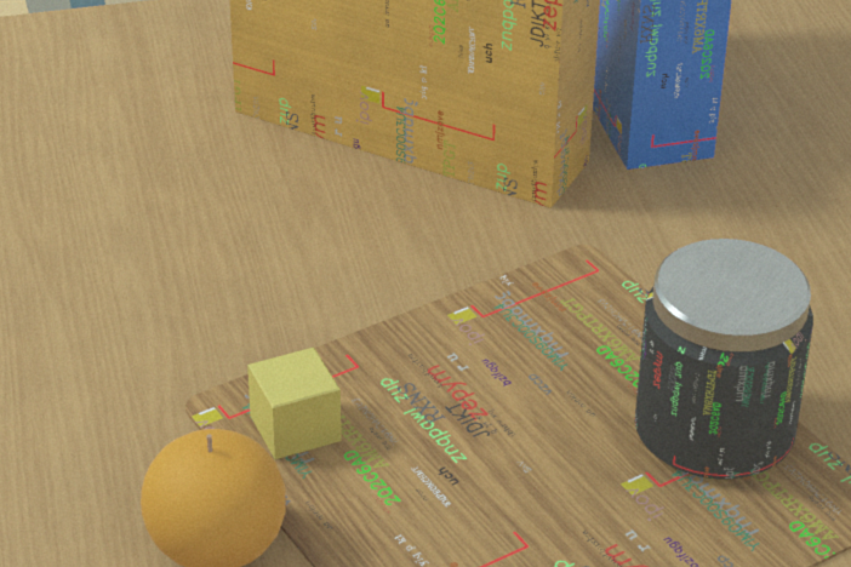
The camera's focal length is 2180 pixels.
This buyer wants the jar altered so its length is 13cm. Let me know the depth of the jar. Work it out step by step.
Real size ≈ 12.9 cm
Endpoints: (712, 478), (736, 241)
Apparent size = √((736 − 712)² + (478 − 241)²) = 238 px
Distance from the camera = focal length × real size ÷ apparent size = 2180 × 12.9 ÷ 238 = 118.2 cm
